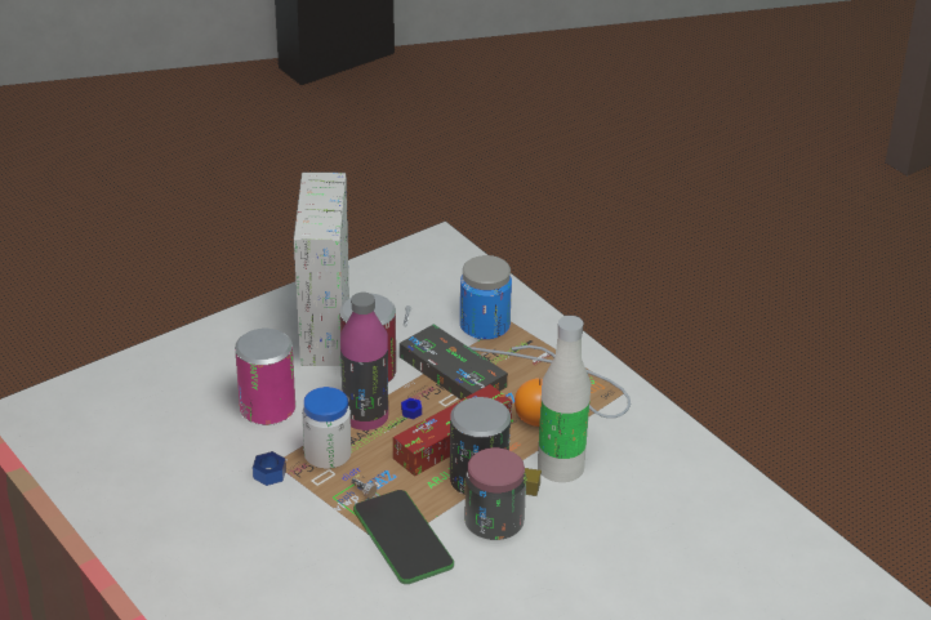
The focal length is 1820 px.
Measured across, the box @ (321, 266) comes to 7 centimetres.
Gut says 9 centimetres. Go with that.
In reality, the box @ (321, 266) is 7 centimetres wide.
